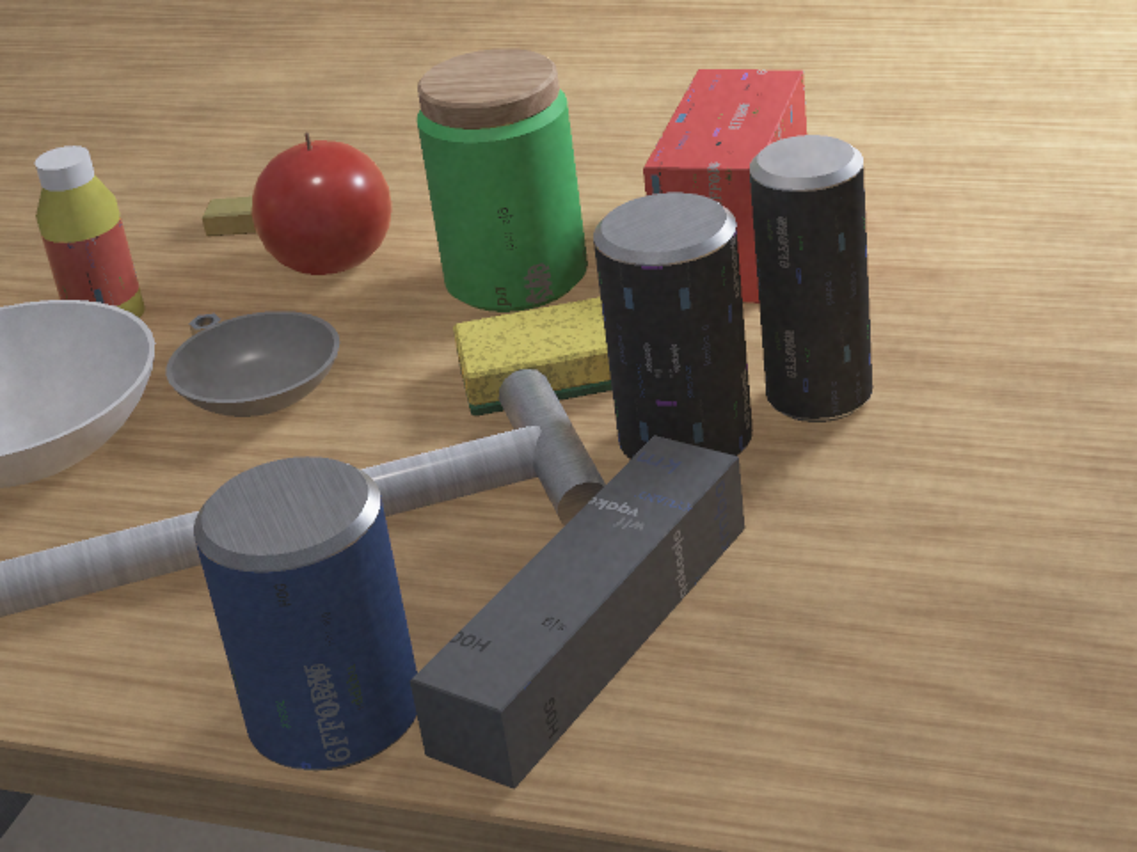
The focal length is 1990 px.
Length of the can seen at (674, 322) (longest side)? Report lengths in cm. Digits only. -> 11.7
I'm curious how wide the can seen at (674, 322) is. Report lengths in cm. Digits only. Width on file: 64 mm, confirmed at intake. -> 6.4
